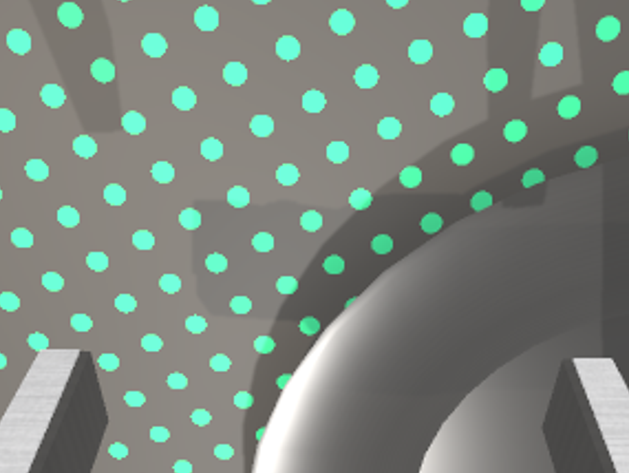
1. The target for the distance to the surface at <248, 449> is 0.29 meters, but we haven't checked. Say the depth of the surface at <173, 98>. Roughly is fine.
roughly 0.16 meters
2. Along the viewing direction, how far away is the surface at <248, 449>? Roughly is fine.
roughly 0.21 meters
